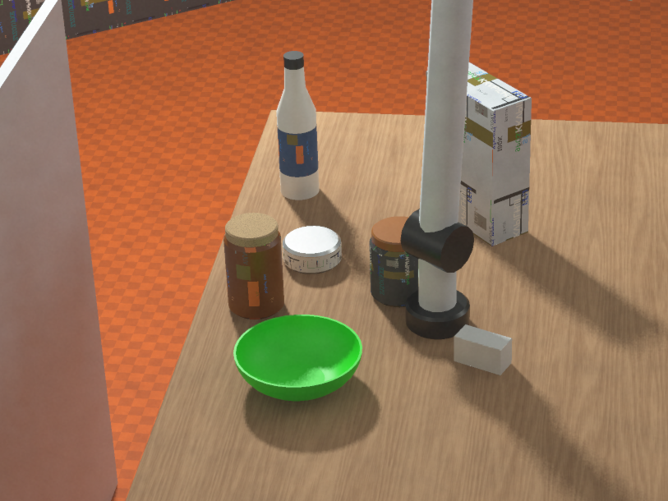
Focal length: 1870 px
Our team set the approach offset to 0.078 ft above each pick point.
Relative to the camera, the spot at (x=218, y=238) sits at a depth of 14 ft.
